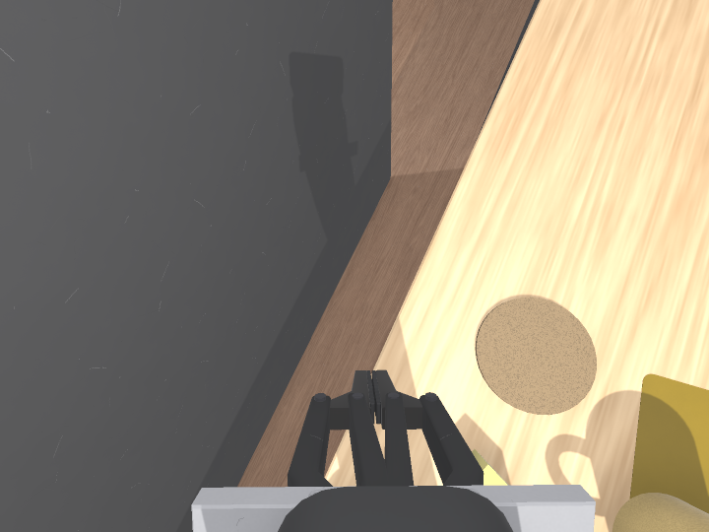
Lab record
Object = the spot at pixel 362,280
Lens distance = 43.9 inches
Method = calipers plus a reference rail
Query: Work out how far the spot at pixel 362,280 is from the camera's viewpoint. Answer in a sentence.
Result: Along the camera's viewing axis, the spot at pixel 362,280 is 43.9 inches out.
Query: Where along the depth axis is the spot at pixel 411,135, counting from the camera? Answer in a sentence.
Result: Measured from the camera, the spot at pixel 411,135 is 48.8 inches away.
